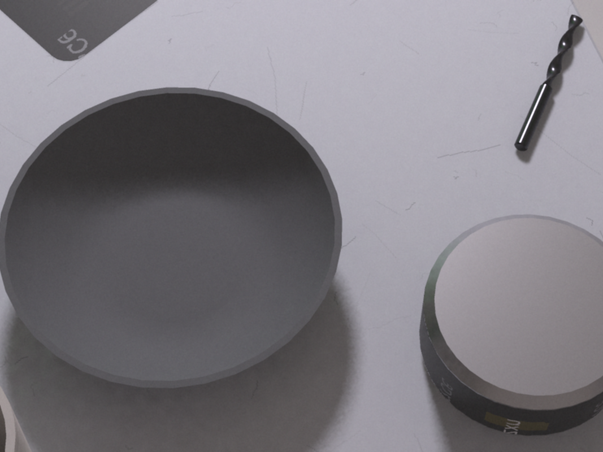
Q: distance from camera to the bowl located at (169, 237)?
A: 0.63 meters
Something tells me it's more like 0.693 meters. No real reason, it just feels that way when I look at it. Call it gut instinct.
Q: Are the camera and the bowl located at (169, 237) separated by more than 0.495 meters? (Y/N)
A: Y
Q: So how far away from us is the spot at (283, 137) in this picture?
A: 0.625 meters
